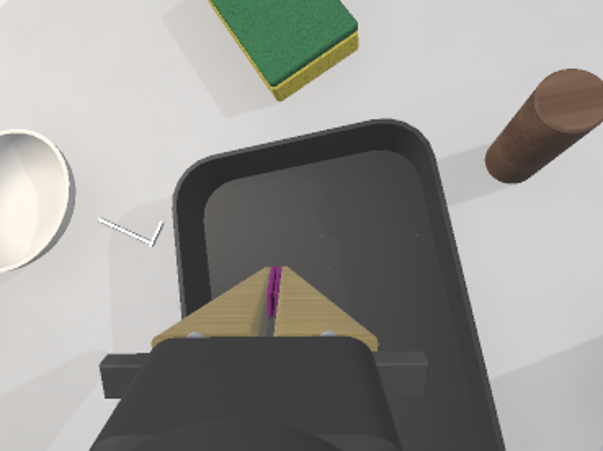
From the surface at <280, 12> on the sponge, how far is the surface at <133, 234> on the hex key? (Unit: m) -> 0.182 m or so.
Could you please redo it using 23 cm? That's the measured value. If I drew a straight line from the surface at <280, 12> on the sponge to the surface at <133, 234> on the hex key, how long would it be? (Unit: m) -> I get 0.23 m.
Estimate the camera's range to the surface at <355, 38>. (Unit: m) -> The depth is 0.332 m.
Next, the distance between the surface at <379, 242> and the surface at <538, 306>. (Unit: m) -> 0.121 m
